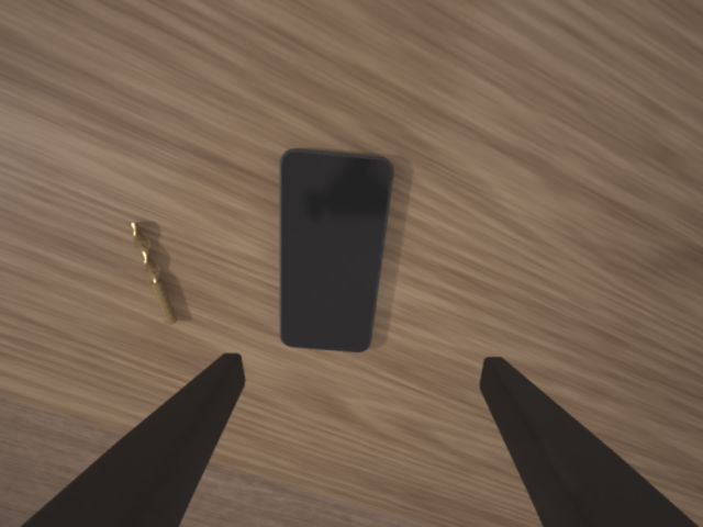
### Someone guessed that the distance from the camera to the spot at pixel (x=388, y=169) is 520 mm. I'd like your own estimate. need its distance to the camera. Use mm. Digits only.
190

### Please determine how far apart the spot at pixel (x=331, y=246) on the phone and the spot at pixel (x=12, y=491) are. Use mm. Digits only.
2709

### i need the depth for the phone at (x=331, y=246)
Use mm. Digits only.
210

